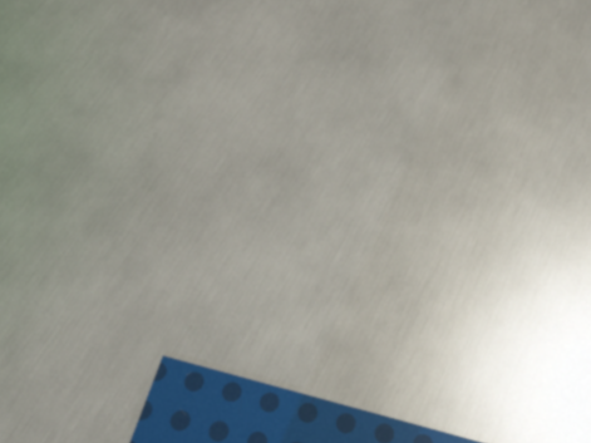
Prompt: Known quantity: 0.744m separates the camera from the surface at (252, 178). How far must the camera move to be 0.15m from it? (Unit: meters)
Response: It works out to 0.594m.

